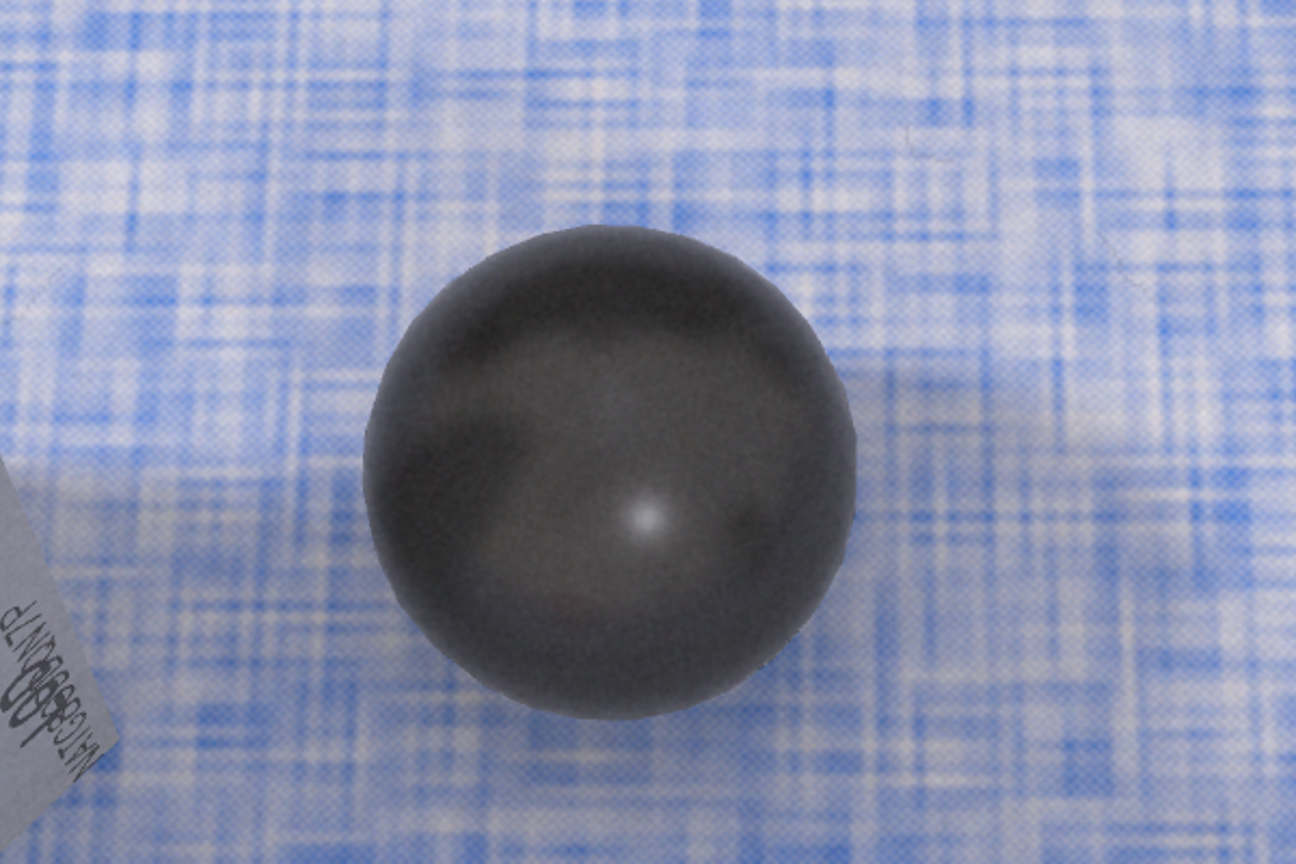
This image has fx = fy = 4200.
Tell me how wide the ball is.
Something like 65mm.
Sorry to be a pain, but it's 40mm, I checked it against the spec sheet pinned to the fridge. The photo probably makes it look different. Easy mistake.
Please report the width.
40mm, going by the figure you gave.
